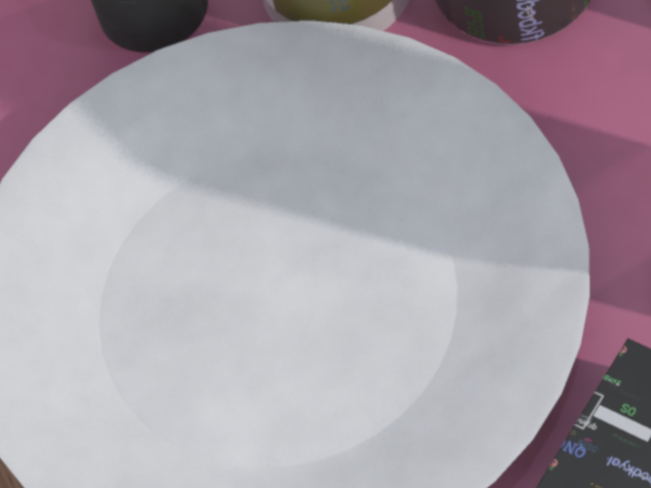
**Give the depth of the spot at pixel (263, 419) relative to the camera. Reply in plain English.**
1.047 m, roughly.

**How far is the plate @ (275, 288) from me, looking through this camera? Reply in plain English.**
Its depth is about 1.078 m.

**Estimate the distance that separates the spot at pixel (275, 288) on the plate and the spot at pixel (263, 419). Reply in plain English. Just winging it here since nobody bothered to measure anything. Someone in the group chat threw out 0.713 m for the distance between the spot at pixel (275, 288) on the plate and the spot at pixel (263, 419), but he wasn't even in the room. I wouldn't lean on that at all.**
That's roughly 0.061 m.

